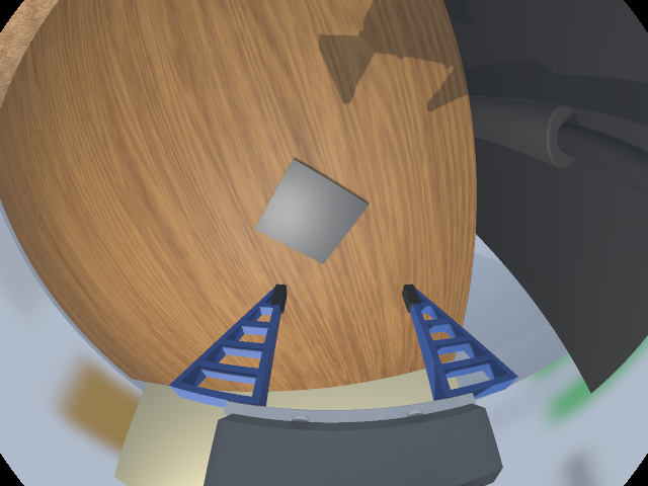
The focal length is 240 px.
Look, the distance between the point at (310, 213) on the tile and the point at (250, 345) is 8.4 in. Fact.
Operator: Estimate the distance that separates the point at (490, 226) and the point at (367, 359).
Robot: 26.9 in
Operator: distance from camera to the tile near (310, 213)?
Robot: 11.5 in
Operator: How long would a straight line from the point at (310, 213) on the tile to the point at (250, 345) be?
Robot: 8.4 in
